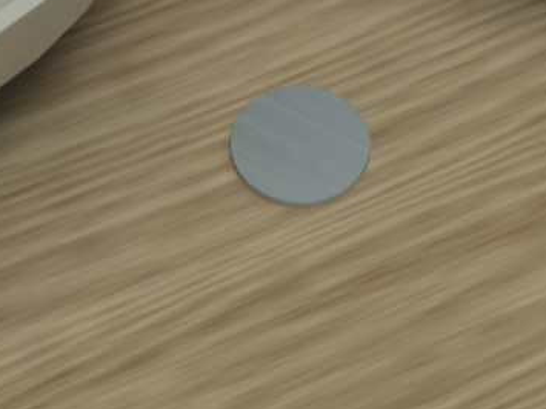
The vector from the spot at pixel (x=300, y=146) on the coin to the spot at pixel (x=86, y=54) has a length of 45 millimetres.
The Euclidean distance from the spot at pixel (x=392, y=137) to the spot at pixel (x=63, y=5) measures 75 millimetres.
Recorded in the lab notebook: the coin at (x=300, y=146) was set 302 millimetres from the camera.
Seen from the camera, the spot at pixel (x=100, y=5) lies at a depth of 320 millimetres.
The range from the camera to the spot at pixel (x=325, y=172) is 299 millimetres.
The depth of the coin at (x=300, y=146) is 302 millimetres.
